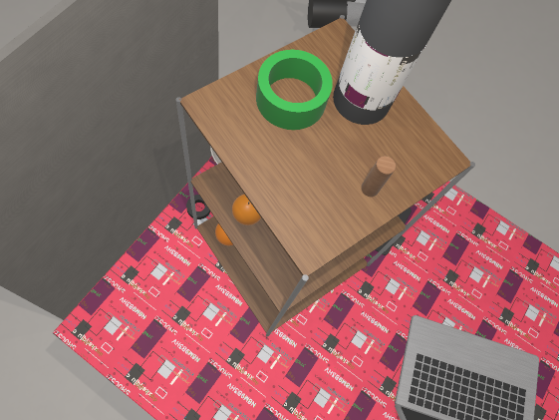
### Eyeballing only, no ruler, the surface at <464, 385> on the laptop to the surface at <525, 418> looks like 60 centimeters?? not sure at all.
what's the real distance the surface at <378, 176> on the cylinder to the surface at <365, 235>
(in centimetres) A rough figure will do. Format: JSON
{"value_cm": 9}

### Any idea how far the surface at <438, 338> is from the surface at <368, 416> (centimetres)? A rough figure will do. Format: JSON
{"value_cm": 25}

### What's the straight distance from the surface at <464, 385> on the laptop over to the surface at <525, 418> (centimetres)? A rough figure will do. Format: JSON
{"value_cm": 15}

